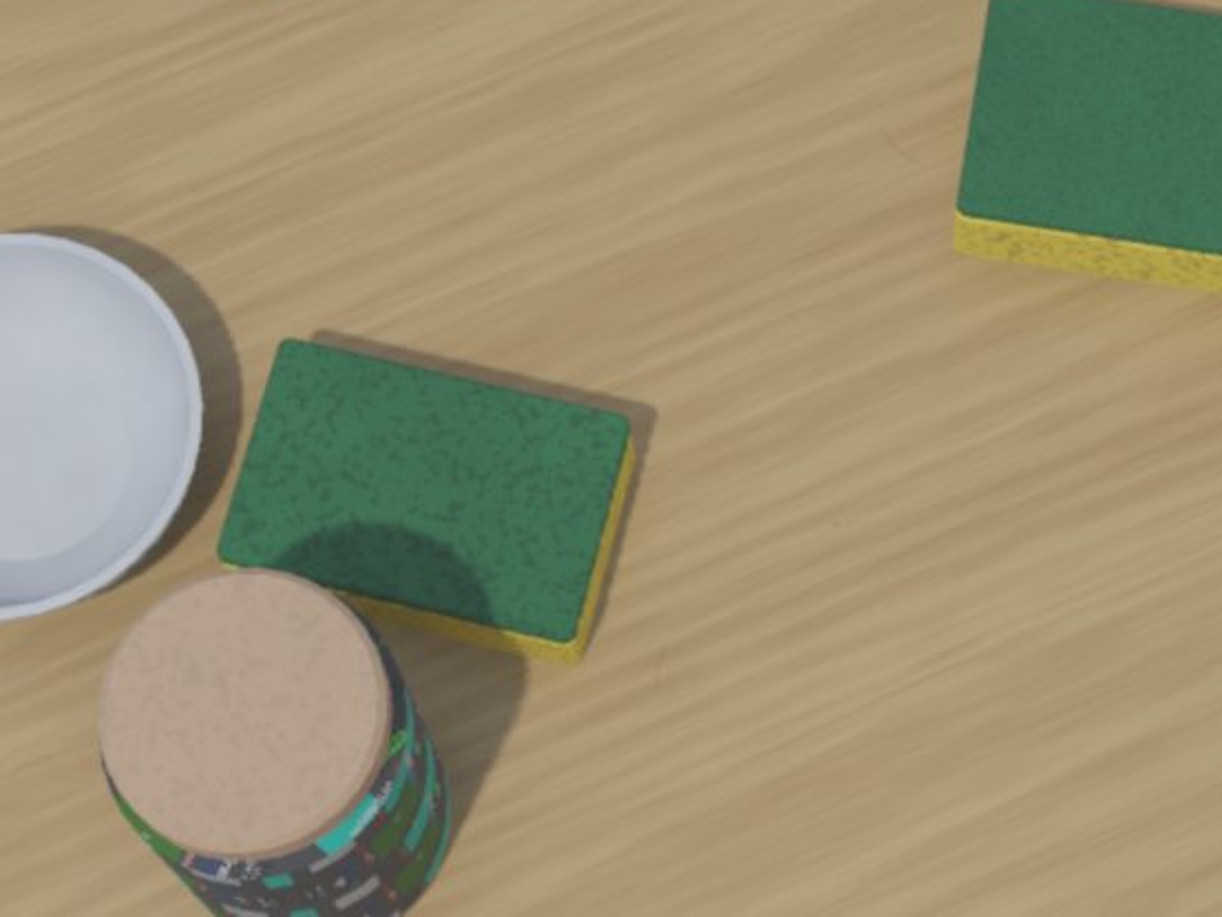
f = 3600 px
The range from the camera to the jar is 84 centimetres.
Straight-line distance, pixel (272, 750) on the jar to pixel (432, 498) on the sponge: 14 centimetres.
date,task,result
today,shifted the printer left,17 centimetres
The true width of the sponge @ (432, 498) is 7 centimetres.
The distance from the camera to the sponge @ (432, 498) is 97 centimetres.
